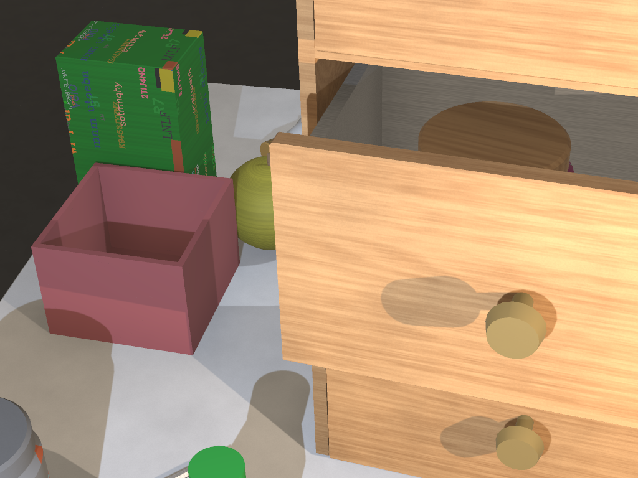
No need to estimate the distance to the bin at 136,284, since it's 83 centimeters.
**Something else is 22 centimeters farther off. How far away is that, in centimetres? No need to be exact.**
105

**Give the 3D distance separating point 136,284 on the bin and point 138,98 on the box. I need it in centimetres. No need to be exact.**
15

